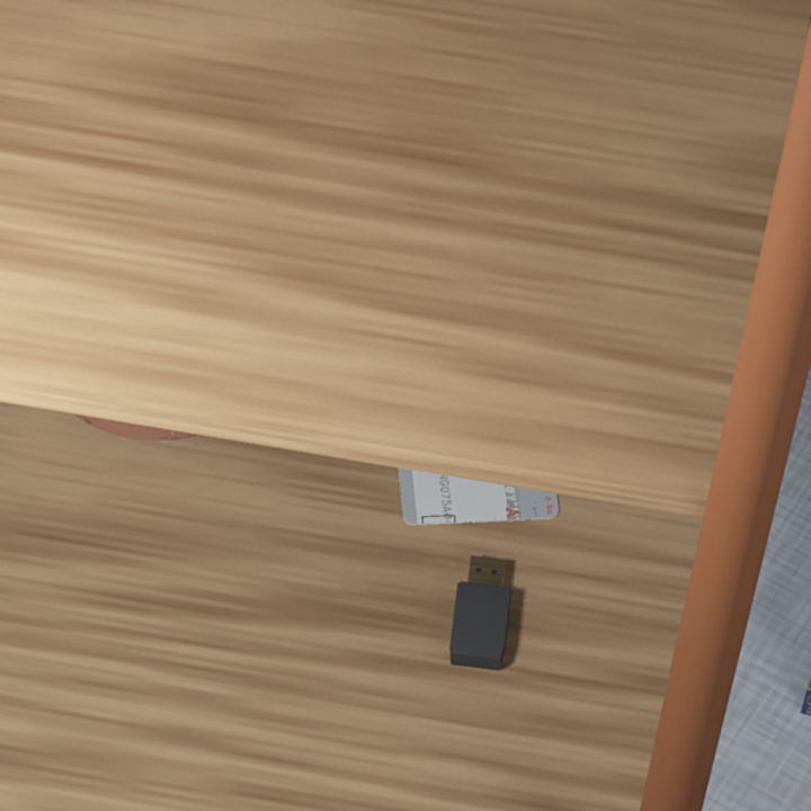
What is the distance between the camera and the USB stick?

1.48 metres

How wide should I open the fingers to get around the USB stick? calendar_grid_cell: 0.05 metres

0.02 metres

